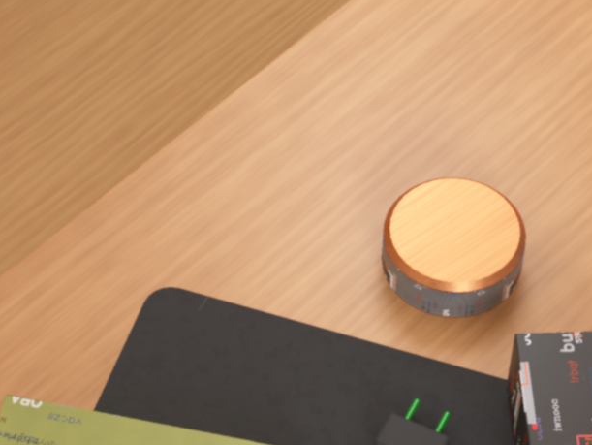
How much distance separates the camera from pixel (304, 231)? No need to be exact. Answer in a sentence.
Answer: I'd estimate 120 centimetres.
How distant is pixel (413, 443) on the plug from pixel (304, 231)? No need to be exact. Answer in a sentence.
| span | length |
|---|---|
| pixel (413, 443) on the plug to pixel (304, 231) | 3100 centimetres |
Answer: That 3100 centimetres doesn't fit this picture. I'd estimate 17 centimetres.
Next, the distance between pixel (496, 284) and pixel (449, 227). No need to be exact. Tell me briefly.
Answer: About 5 centimetres.
